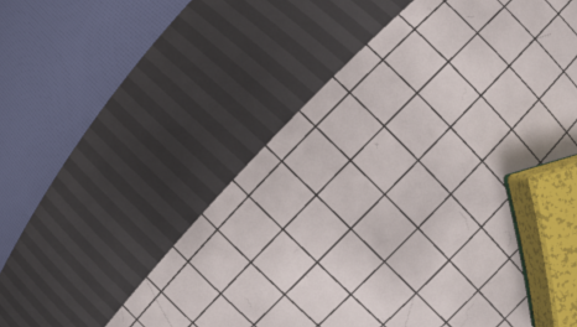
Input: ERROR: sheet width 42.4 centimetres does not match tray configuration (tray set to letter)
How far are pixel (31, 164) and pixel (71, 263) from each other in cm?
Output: 115.3 centimetres
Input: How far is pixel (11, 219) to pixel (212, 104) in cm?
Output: 129.3 centimetres
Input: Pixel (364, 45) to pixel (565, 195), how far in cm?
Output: 13 centimetres
